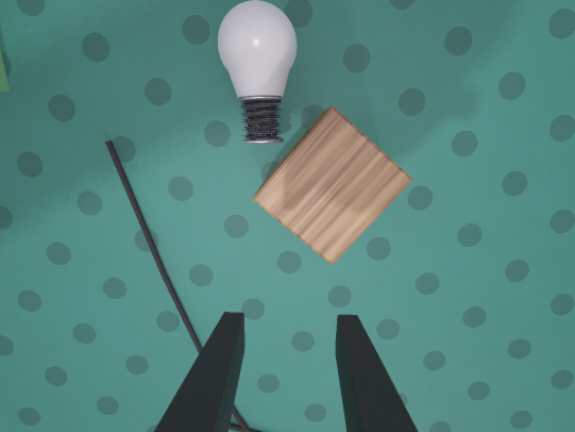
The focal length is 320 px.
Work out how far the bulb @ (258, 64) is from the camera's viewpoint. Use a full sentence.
The camera is separated from the bulb @ (258, 64) by 6.4 in.
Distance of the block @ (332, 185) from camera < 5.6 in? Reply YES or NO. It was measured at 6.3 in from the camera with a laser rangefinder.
NO
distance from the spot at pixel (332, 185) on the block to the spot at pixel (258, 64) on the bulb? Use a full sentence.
A straight line from the spot at pixel (332, 185) on the block to the spot at pixel (258, 64) on the bulb would be 2.9 in long.
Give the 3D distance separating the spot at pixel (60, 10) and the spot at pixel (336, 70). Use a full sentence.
The 3D distance between the spot at pixel (60, 10) and the spot at pixel (336, 70) comes to 6.8 in.
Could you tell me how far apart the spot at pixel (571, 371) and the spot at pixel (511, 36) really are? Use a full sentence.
As the crow flies, the spot at pixel (571, 371) to the spot at pixel (511, 36) is 9.9 in.
